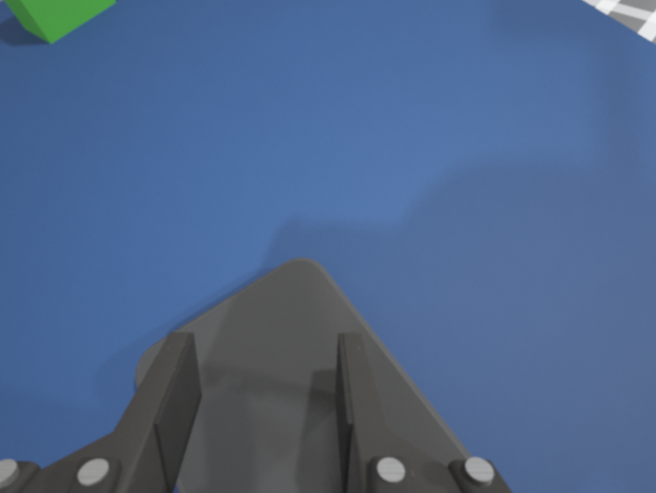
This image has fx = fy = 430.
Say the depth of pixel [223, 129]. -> Pixel [223, 129] is at a depth of 19.7 cm.
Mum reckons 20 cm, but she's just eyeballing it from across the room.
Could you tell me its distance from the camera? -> Measured from the camera, pixel [223, 129] is 19.7 cm away.
